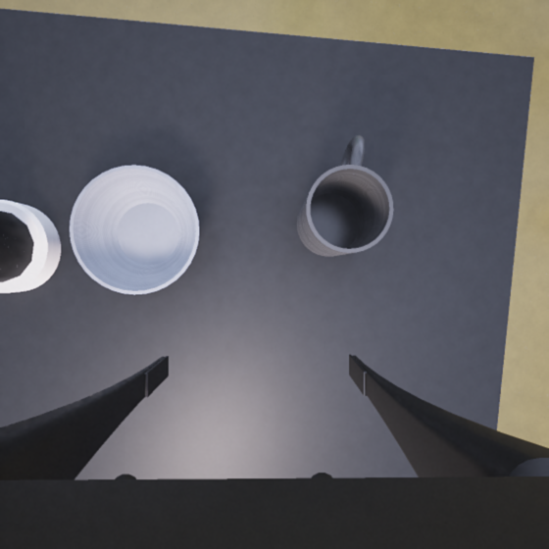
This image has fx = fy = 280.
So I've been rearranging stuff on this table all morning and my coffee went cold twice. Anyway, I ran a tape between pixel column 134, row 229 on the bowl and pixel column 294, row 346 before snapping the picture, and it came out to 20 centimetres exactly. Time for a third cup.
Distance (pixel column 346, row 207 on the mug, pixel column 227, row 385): 22 centimetres
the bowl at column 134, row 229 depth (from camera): 28 centimetres
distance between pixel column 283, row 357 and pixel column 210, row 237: 14 centimetres
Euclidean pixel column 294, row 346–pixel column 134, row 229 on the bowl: 20 centimetres
